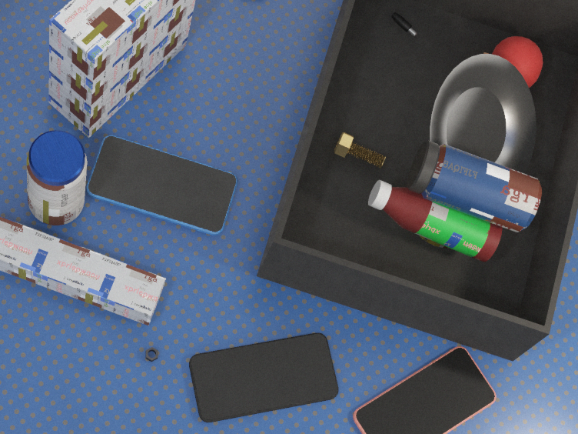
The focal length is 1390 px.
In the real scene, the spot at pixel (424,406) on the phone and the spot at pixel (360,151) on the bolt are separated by 1 ft, point to point.
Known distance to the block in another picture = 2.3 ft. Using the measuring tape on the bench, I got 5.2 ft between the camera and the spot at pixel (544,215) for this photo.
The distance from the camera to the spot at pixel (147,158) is 5 ft.
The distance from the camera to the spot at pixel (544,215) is 5.2 ft.
